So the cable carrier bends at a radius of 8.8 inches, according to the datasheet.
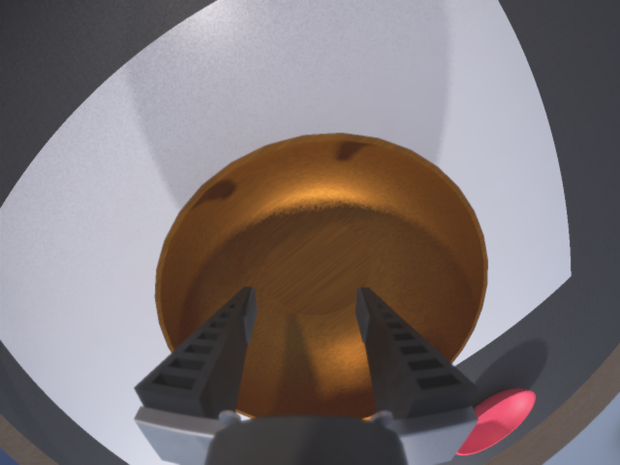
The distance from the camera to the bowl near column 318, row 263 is 7.7 inches.
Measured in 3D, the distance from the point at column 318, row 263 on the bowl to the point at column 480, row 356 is 8.2 inches.
